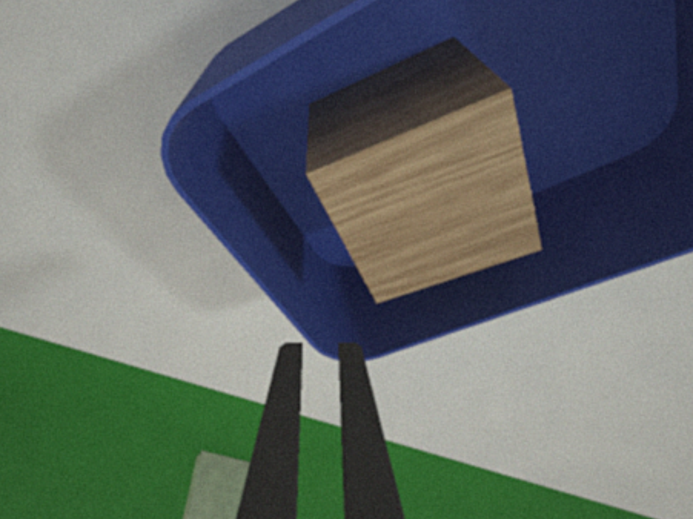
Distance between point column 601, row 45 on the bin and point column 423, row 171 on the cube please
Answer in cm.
Estimated: 10.1 cm.

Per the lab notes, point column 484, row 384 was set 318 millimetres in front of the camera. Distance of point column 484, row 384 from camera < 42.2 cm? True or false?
true

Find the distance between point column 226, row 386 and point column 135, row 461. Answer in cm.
Straight line: 222.9 cm.

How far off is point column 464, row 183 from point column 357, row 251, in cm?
4.2 cm

